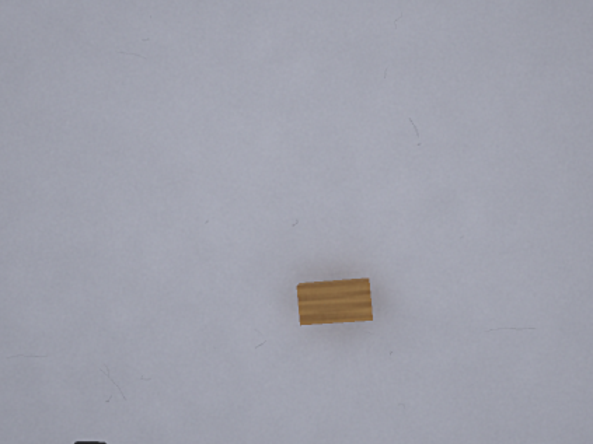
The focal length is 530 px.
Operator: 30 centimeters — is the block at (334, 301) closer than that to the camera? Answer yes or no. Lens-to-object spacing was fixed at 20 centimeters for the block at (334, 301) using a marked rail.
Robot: yes
